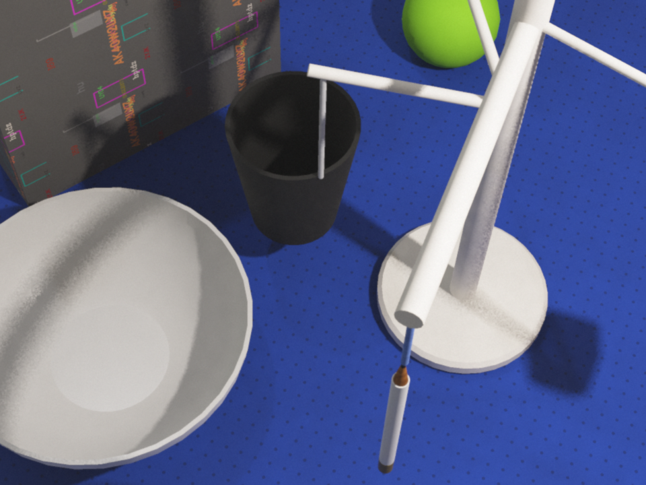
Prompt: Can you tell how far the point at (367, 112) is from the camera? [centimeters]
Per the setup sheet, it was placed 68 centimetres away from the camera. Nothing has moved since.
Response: 68 centimetres

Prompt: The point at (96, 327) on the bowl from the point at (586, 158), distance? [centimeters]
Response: Roughly 29.2 centimetres

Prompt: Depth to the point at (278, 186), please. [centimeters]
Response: Roughly 53.3 centimetres

